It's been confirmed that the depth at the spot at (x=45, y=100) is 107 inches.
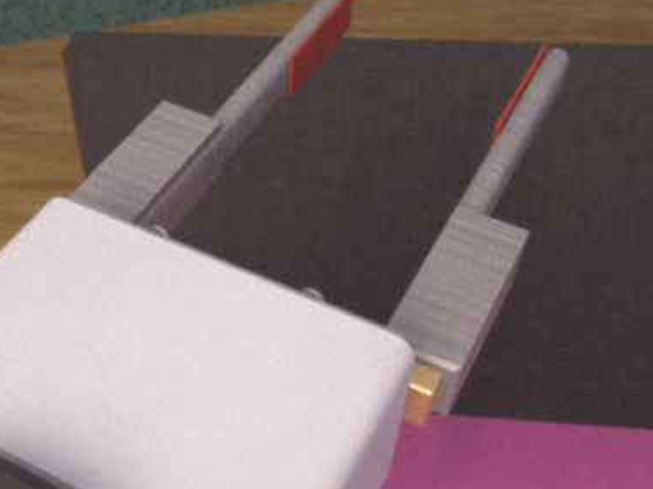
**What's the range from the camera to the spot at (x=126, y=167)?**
12 inches

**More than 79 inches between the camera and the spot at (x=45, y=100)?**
Yep

